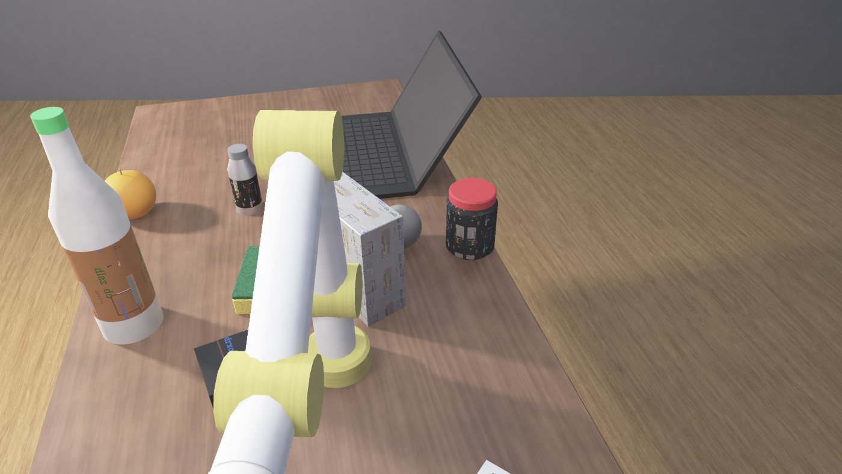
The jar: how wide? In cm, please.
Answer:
7.1
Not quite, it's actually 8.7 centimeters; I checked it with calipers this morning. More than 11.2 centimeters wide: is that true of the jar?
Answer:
No
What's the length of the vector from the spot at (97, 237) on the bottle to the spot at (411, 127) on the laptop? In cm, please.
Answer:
75.8
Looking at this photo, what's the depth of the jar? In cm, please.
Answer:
103.4
